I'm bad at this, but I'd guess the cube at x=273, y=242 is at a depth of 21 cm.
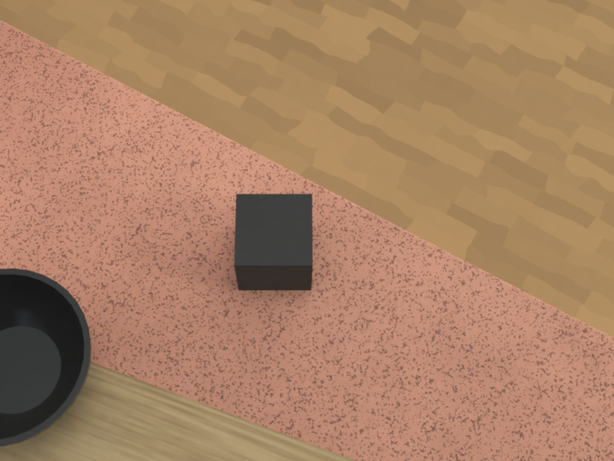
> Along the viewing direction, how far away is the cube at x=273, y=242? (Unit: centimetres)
44.2 cm
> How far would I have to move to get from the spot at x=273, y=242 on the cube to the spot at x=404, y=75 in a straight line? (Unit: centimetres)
113.2 cm
